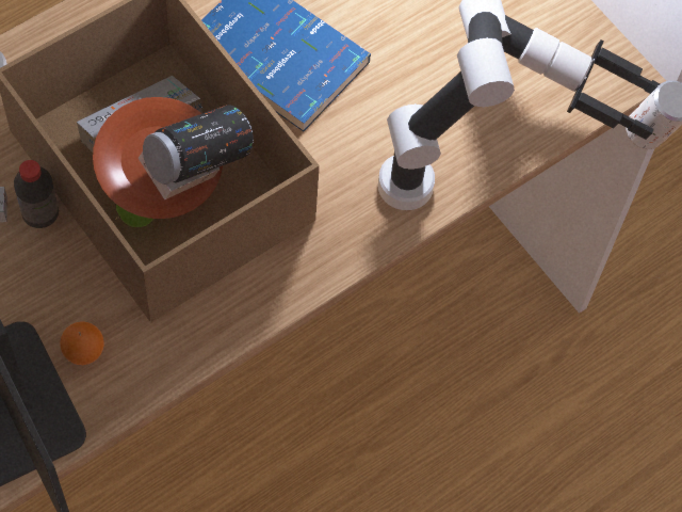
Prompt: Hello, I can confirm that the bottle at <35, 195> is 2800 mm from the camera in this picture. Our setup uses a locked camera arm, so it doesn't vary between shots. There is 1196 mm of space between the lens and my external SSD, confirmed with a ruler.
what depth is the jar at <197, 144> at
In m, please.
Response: 2.72 meters.

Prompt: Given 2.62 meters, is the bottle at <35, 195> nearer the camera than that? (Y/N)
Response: N.

